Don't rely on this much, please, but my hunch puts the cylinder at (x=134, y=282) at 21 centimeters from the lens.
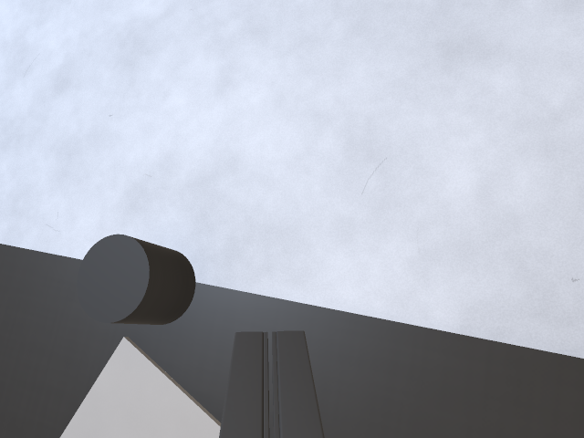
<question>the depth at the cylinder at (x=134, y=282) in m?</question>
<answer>0.236</answer>
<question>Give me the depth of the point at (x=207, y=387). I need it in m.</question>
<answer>0.259</answer>
